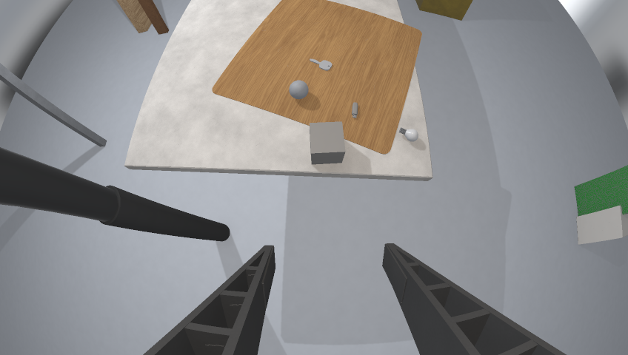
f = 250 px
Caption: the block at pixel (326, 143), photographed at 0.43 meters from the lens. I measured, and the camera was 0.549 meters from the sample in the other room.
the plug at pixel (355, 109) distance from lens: 0.506 meters.
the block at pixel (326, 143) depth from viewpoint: 0.43 meters.
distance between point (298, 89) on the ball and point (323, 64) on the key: 0.116 meters.
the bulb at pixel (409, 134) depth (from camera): 0.477 meters.
